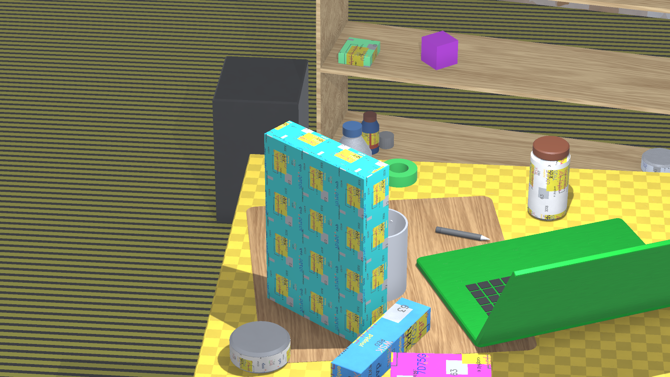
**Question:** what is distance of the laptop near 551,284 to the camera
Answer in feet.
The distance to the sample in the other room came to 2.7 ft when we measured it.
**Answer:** 8.8

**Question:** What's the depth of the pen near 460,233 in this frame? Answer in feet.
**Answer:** 10

